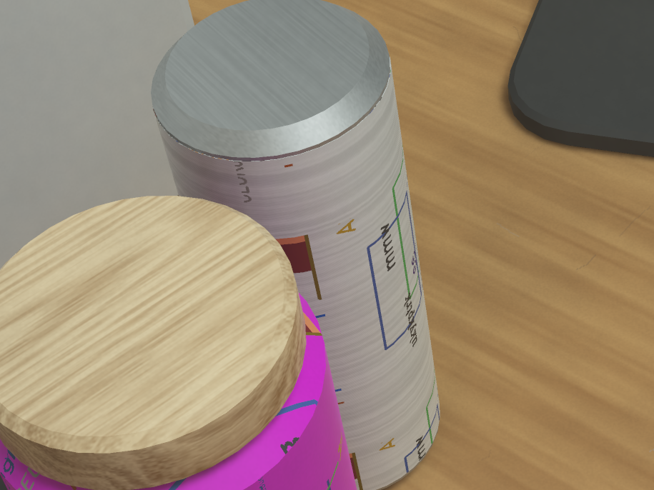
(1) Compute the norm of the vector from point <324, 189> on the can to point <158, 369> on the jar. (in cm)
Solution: Roughly 7.7 cm in a straight line.
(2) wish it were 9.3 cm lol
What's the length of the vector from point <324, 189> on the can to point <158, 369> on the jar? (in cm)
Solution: Straight line: 7.7 cm.
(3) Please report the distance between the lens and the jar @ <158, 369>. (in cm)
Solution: That's 26.3 cm.
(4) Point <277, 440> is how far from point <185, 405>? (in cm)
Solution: roughly 2.2 cm
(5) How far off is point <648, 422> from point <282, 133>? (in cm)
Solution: Roughly 15.5 cm.
